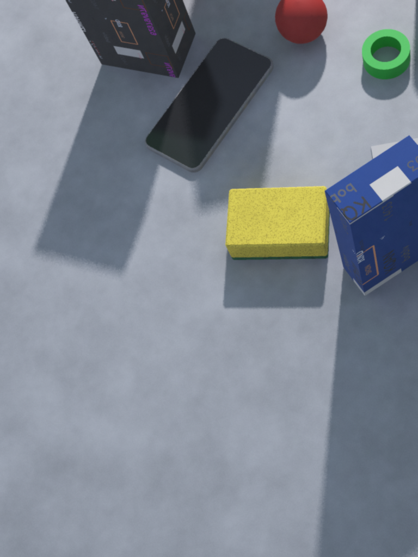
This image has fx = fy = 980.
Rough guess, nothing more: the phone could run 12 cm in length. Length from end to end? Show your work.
Depth ≈ 107.4 cm
Opposite edges: (168, 160), (248, 48)
Size in the image = √((248 - 168)² + (160 - 48)²) = 138 px
True size = depth · size in the image / focal length = 107.4 · 138 / 980 = 15.1 cm
